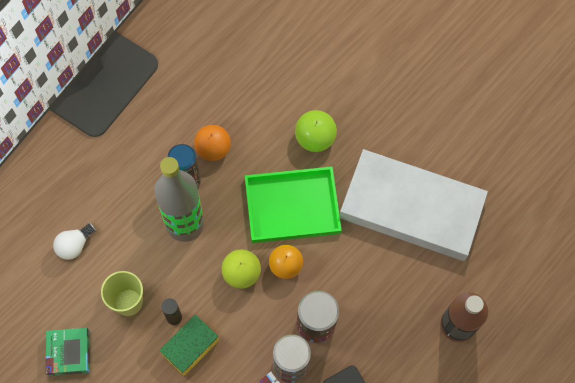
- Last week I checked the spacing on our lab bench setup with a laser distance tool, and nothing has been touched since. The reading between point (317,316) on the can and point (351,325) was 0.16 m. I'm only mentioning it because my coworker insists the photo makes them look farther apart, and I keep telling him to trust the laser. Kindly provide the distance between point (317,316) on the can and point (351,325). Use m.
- 0.16 m
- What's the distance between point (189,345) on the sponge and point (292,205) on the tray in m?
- 0.43 m
